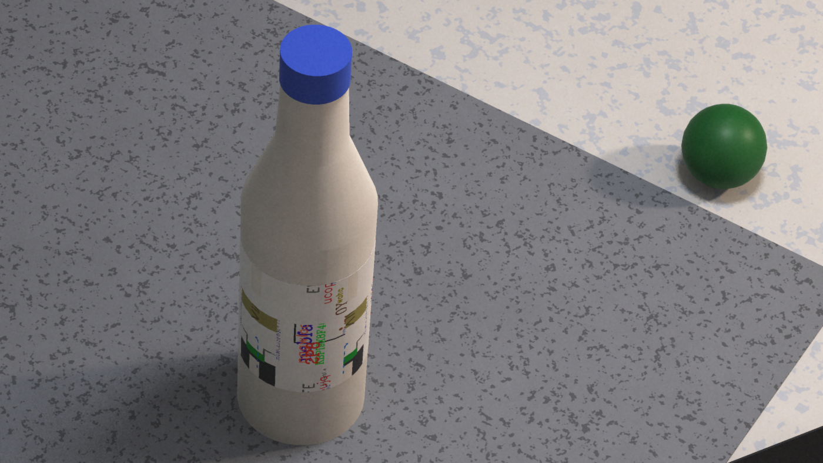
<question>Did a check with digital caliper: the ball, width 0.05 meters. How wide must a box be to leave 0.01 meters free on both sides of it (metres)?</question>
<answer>0.07 meters</answer>
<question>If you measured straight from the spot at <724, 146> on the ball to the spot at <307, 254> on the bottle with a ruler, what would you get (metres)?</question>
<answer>0.33 meters</answer>
